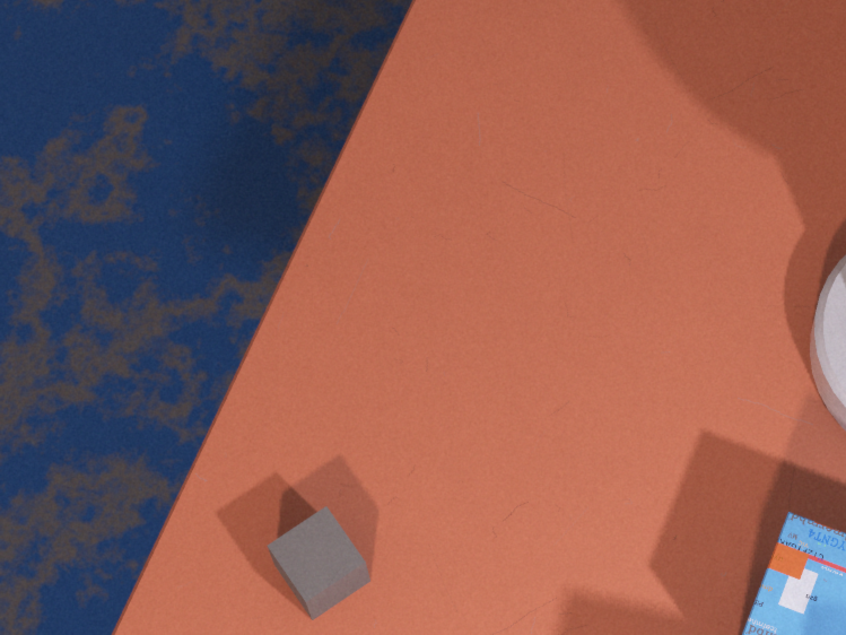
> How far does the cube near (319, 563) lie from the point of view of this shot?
That's 1.22 meters.
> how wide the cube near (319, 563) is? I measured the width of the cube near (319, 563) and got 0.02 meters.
It's 0.02 meters.
